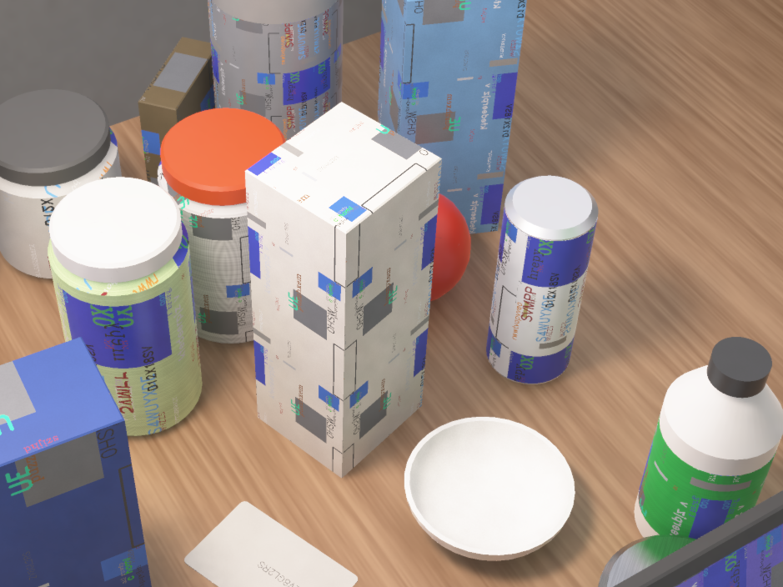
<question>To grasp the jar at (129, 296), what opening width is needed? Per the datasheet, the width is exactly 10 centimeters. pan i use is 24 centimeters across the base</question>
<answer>10 centimeters</answer>
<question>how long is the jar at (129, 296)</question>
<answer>approximately 21.1 centimeters</answer>
